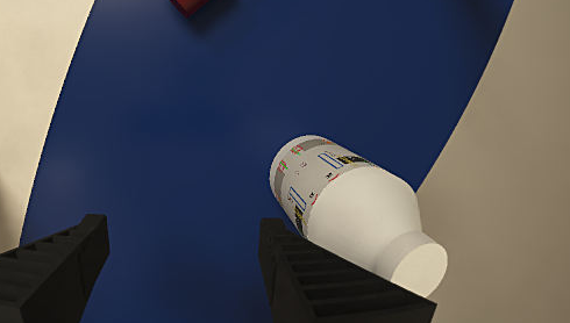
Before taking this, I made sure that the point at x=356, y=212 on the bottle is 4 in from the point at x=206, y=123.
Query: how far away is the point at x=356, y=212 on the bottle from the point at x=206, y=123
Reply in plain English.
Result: You said it's 4 in.
